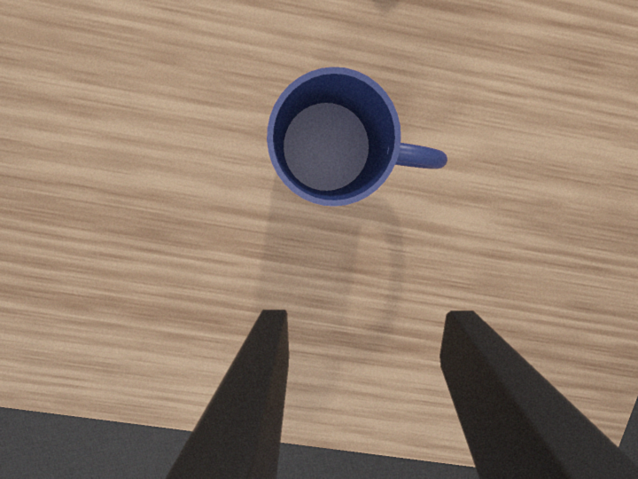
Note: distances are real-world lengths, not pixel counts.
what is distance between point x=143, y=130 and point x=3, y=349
Around 207 millimetres.
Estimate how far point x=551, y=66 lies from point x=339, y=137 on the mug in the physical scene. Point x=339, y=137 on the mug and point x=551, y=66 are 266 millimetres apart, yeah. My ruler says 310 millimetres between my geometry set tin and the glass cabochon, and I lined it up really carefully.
266 millimetres.
